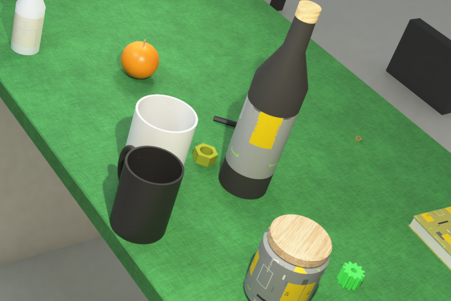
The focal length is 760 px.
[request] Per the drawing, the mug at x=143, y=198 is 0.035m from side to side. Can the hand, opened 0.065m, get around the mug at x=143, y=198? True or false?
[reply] True.
